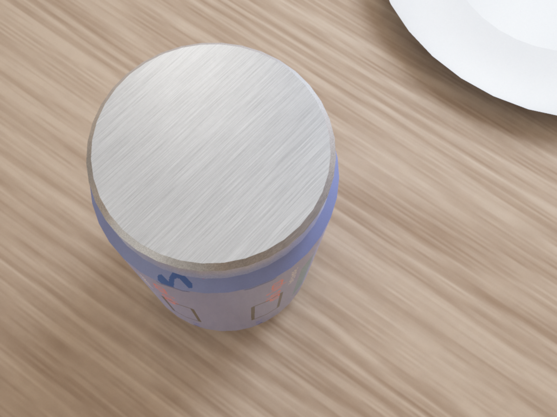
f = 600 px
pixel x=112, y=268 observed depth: 312 mm
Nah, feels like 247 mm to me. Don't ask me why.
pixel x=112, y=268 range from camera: 312 mm
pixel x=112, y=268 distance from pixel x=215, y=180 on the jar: 145 mm
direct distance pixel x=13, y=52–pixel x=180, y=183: 218 mm
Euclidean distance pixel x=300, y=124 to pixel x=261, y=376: 151 mm
